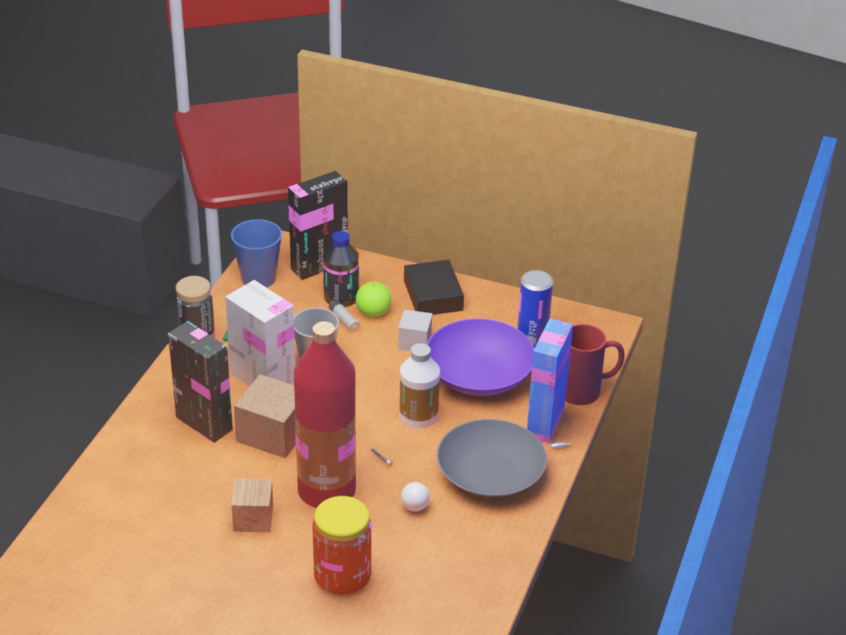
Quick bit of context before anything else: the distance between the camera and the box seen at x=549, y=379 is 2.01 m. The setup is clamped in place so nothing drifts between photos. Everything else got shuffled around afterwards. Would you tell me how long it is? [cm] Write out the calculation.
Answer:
Distance from the camera ≈ 201.0 cm (as stated)
Edge pixels: (542, 442), (555, 320)
Span in the image = √((555 − 542)² + (442 − 320)²) = 123 px
Focal length ≈ 1630 px
Real span = distance from the camera × span in the image / focal length = 201.0 × 123 / 1630 = 15.2 cm
